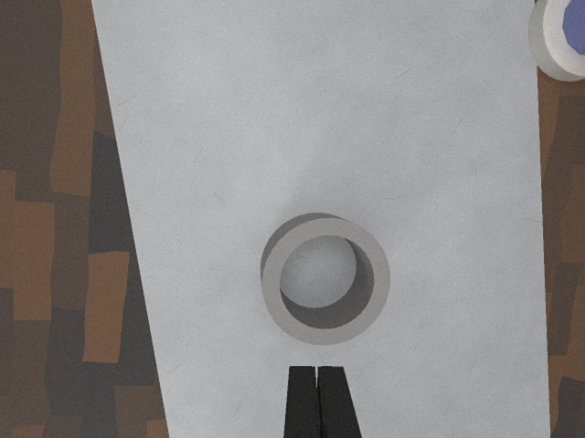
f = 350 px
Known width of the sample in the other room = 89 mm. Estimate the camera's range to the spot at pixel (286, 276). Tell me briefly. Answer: Roughly 323 mm.
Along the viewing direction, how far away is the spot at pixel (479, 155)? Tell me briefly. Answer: Around 333 mm.
